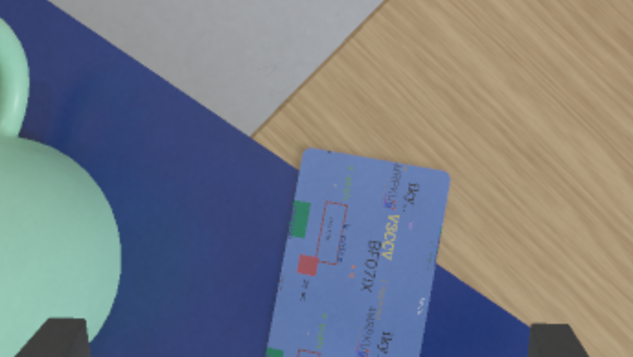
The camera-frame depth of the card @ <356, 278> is 31 centimetres.
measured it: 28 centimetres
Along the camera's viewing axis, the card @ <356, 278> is 28 centimetres out.
